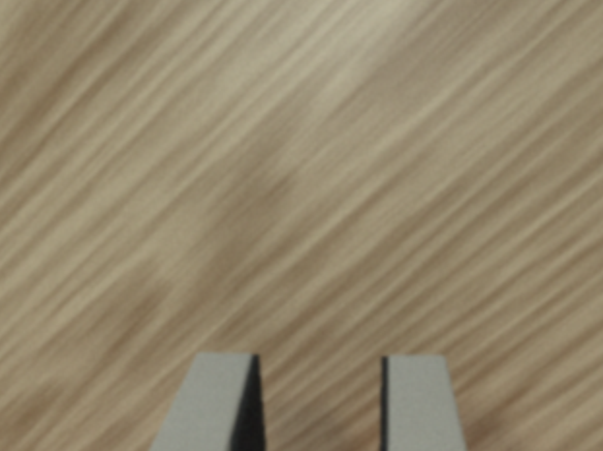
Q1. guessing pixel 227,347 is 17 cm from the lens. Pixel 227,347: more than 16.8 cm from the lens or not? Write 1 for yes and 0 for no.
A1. 0

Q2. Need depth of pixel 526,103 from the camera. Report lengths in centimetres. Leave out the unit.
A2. 11.8

